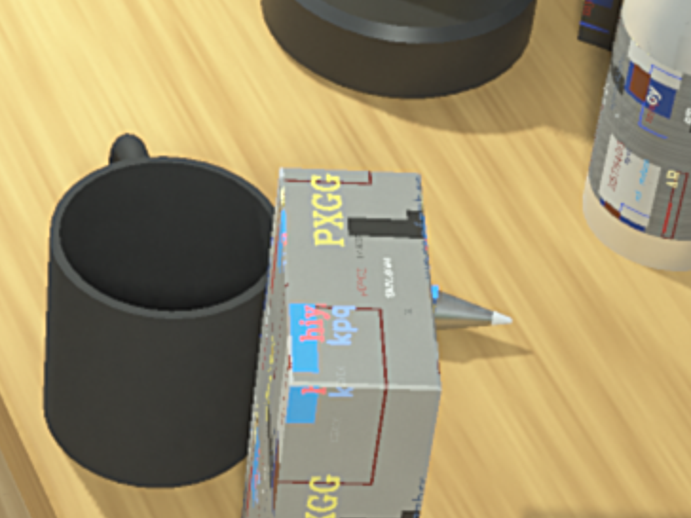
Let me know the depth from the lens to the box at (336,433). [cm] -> 76.8 cm
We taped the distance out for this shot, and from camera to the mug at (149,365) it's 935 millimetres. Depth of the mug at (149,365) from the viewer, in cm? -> 93.5 cm
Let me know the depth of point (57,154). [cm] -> 109 cm
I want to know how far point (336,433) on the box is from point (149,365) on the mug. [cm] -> 15.9 cm
